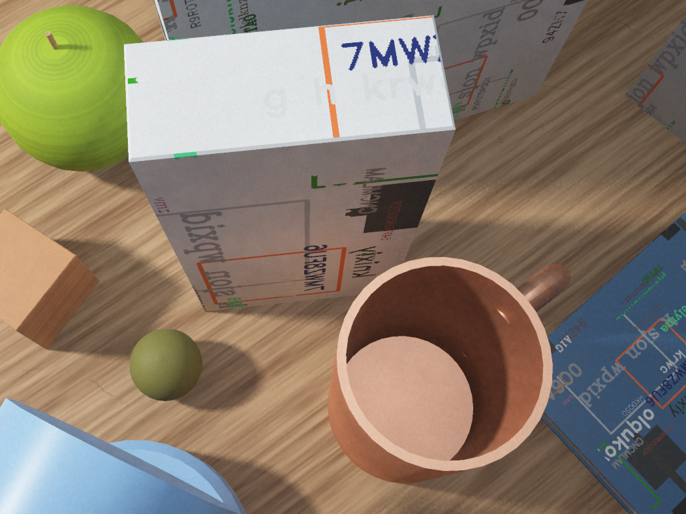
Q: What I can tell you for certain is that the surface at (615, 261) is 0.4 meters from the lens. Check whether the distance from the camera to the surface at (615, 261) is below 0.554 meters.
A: yep
